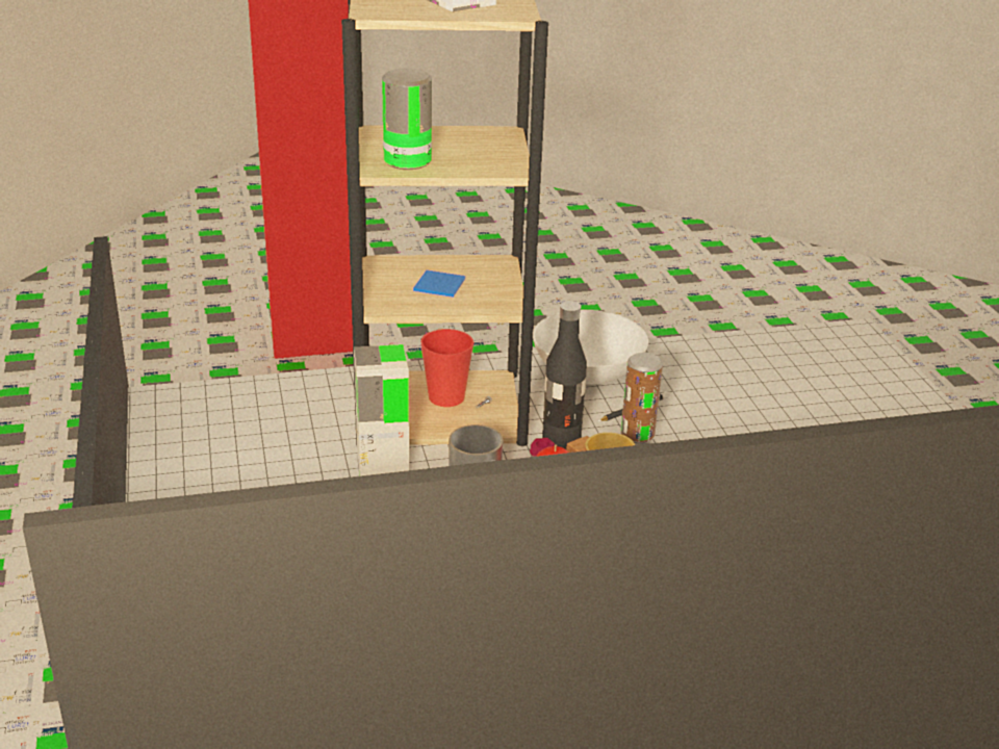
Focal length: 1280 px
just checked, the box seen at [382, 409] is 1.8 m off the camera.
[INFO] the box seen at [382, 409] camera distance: 1.8 m
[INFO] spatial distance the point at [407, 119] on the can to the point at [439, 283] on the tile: 0.3 m
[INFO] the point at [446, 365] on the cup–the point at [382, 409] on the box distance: 0.2 m
